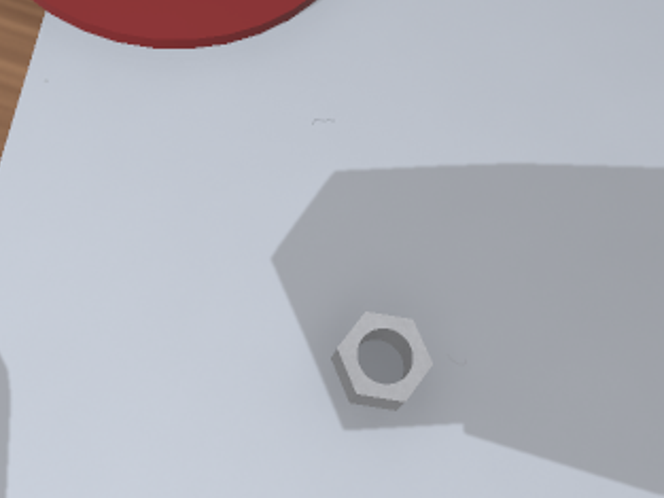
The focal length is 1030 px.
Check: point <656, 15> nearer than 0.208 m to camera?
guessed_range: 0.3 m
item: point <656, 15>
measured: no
No.
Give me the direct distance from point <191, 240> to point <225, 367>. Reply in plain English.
The Euclidean distance from point <191, 240> to point <225, 367> measures 0.027 m.
